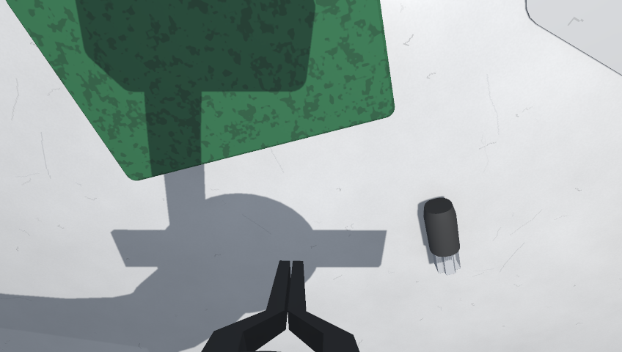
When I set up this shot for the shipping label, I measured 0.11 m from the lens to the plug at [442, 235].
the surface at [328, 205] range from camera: 0.11 m
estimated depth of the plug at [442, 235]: 0.11 m
